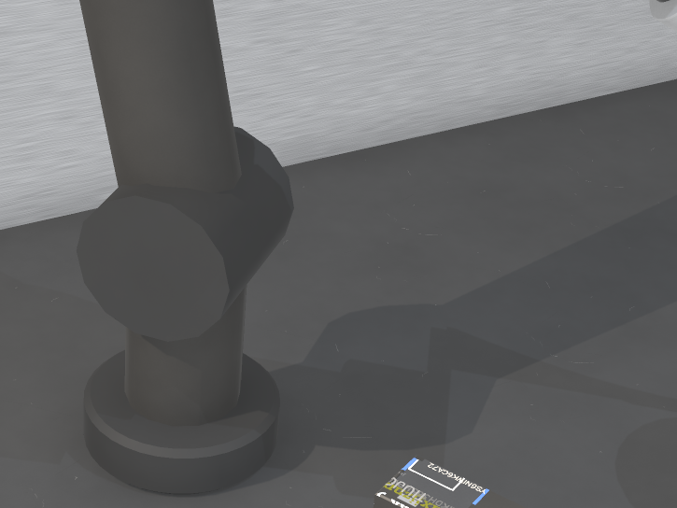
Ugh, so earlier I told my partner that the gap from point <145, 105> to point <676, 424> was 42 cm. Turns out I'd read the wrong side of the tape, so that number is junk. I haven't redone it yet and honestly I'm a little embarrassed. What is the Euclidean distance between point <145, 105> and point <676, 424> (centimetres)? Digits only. 43.3
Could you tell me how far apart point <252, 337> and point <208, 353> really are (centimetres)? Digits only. 16.9
